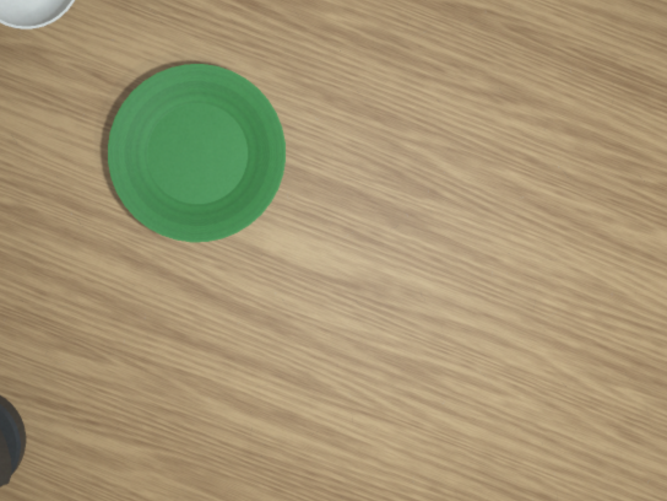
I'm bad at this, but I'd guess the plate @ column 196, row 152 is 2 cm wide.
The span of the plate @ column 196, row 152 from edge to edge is 21 cm.
